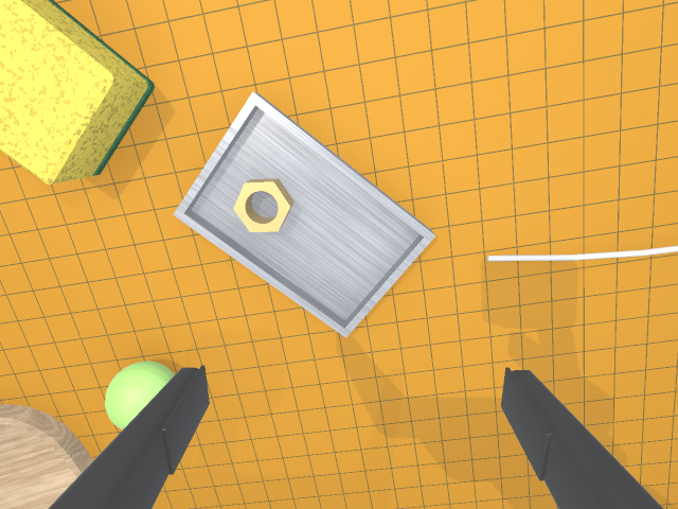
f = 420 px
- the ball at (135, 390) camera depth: 22.8 centimetres
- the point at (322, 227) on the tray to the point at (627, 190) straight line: 16.1 centimetres
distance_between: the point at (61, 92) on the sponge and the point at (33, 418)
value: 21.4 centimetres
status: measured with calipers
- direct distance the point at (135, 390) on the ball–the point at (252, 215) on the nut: 11.6 centimetres
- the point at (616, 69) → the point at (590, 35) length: 2.1 centimetres
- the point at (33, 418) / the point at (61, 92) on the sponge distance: 21.4 centimetres
